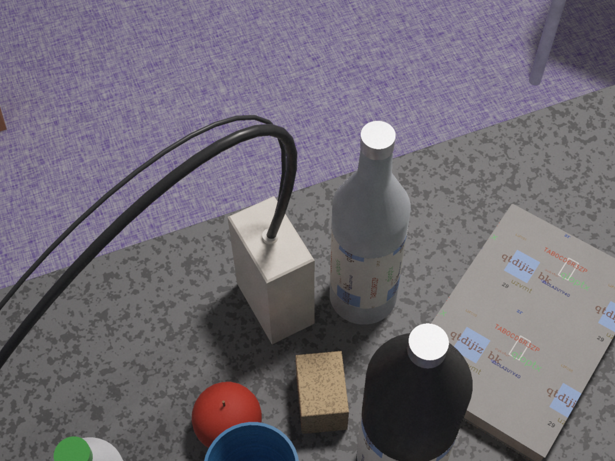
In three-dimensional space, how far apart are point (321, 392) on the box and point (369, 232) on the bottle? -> 18 cm
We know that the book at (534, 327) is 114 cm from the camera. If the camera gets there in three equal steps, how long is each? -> 38 cm
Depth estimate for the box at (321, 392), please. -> 107 cm
